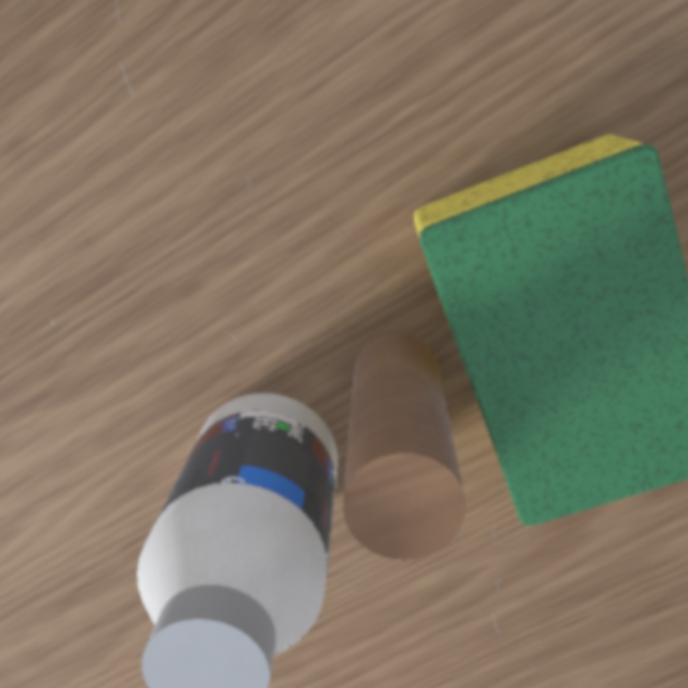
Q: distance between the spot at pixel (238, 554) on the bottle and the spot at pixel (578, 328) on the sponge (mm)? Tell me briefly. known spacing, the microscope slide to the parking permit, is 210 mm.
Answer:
About 111 mm, straight-line.
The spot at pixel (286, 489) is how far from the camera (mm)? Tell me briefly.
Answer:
Somewhere near 216 mm.
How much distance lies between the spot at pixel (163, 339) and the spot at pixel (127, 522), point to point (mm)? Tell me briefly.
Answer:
About 76 mm apart.
